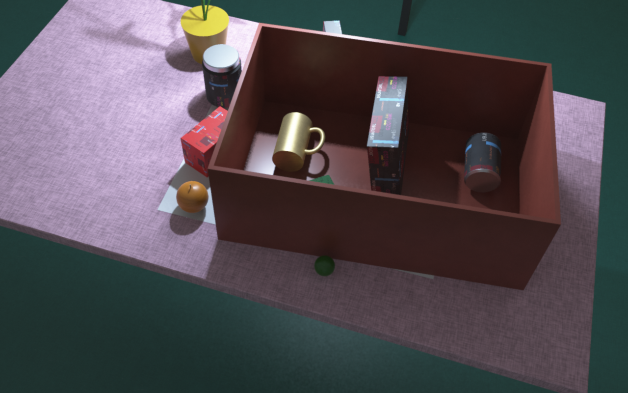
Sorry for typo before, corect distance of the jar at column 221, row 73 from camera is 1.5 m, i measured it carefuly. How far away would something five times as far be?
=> 7.5 m
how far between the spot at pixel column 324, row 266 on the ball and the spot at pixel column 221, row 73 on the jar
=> approximately 0.51 m
